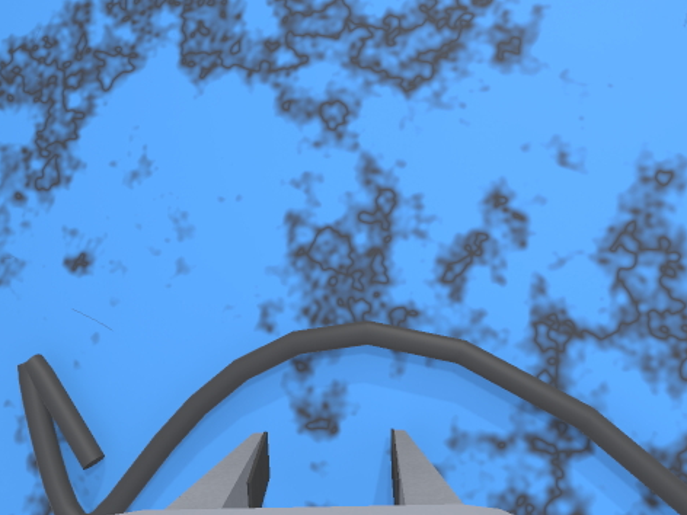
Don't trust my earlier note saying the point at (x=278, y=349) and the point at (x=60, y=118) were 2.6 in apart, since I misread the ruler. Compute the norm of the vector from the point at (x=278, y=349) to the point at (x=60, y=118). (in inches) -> 3.7 in
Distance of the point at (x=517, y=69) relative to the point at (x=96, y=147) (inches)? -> 4.6 in
